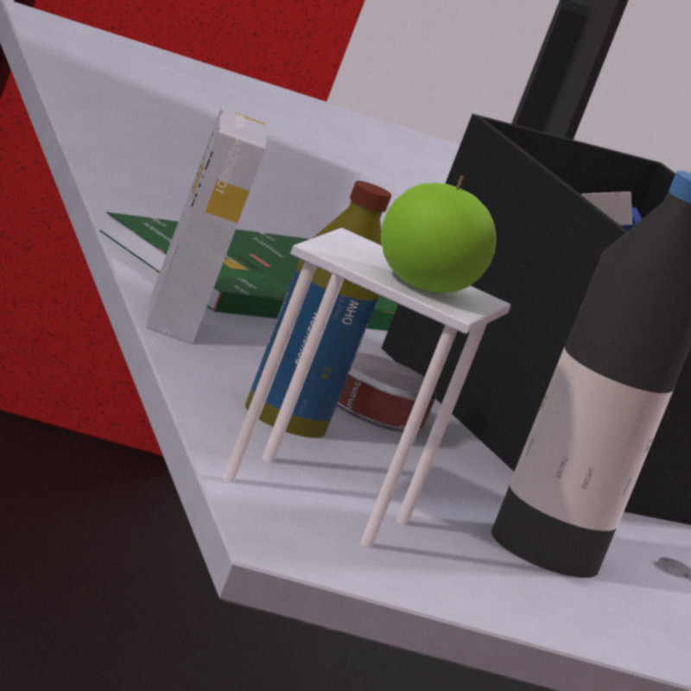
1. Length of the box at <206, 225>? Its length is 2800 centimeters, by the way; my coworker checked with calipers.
It looks closer to 19 centimeters, so I'd double-check that 2800 centimeters.
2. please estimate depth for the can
310 centimeters
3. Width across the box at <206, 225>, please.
4 centimeters
